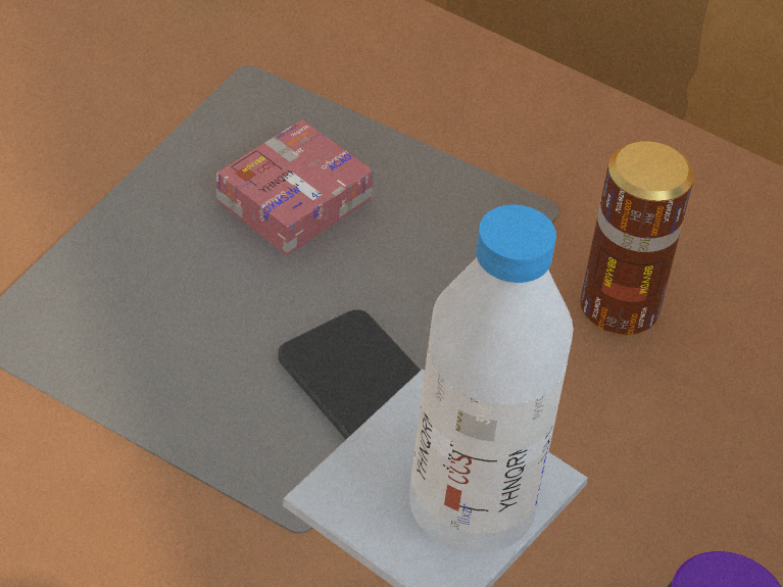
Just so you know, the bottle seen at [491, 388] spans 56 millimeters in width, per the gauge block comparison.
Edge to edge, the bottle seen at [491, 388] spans 56 millimeters.
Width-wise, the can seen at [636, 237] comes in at 51 millimeters.
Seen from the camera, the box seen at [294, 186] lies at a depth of 1314 millimeters.
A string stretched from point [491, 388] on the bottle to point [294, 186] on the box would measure 559 millimeters.
